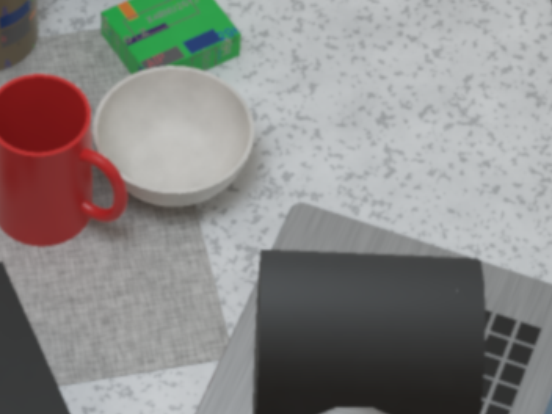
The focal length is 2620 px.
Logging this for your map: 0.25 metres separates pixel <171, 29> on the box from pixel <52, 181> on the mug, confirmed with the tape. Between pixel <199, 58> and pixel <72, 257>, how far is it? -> 0.24 metres
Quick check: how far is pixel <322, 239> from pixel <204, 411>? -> 0.21 metres
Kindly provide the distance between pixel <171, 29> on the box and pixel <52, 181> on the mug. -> 0.25 metres
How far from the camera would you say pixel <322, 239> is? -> 2.3 metres
